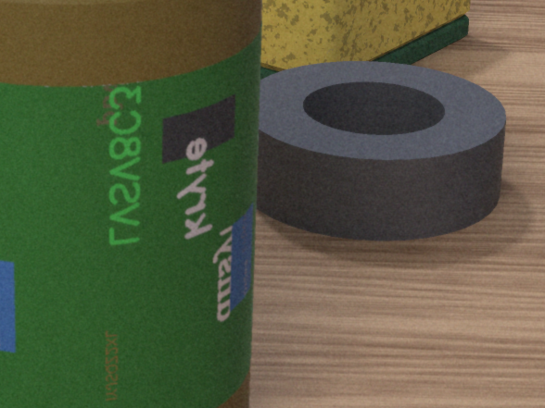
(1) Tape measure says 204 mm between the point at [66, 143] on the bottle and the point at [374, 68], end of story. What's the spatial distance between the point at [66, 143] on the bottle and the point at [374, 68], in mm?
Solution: 204 mm
